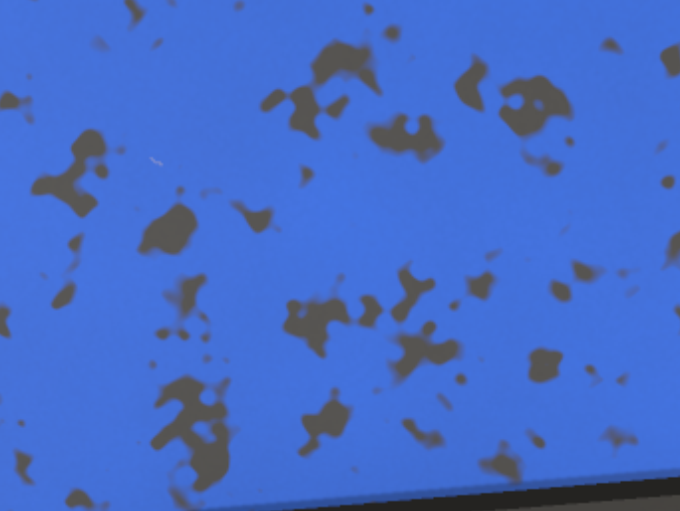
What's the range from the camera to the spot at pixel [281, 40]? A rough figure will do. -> approximately 5 inches
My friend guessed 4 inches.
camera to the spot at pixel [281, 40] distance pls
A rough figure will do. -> approximately 5 inches
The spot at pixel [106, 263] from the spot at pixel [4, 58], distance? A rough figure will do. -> approximately 1 inch
